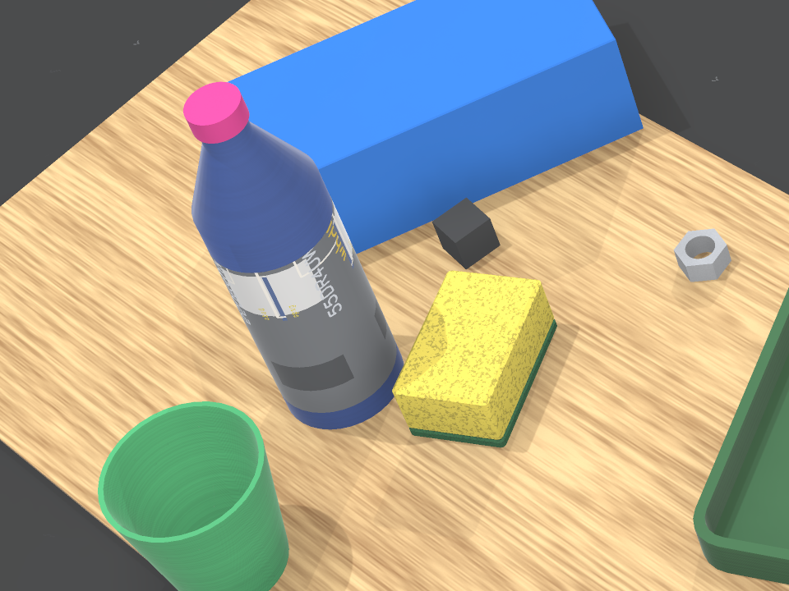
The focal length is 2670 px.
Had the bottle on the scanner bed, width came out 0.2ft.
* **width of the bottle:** 0.2ft.
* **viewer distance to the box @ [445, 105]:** 4.4ft.
